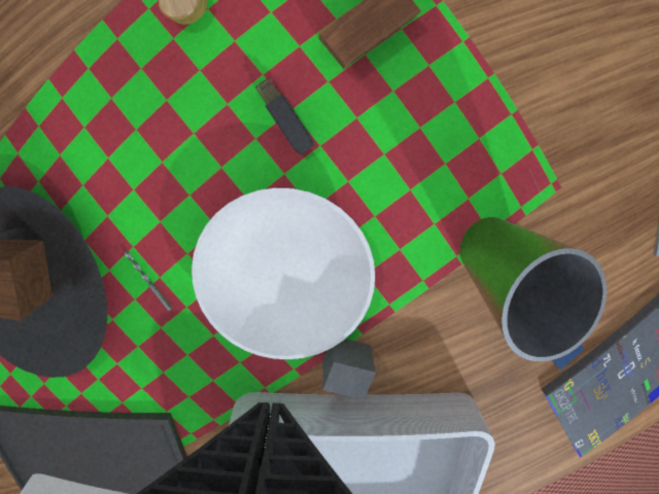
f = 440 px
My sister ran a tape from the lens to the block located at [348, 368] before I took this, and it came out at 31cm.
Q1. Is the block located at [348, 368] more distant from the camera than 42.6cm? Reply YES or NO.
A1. NO

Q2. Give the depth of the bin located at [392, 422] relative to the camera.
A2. about 33cm

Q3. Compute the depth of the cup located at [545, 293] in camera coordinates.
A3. about 27.5cm

